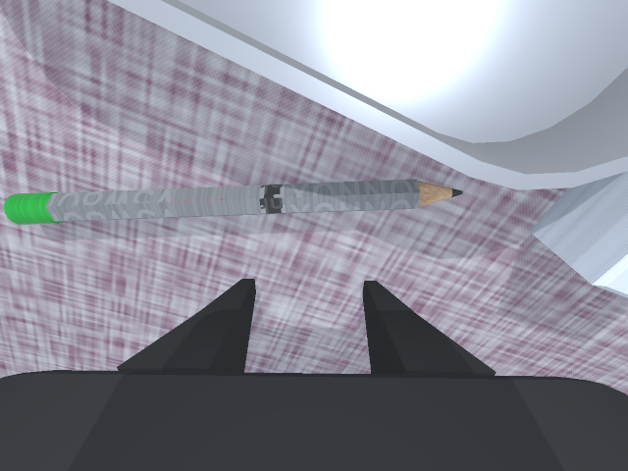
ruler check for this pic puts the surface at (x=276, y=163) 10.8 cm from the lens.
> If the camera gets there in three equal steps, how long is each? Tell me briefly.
Going by the figure you gave, it's 3.6 cm.
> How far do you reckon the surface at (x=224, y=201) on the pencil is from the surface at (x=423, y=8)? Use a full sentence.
Taking depth into account, the surface at (x=224, y=201) on the pencil and the surface at (x=423, y=8) are 8.2 cm apart.
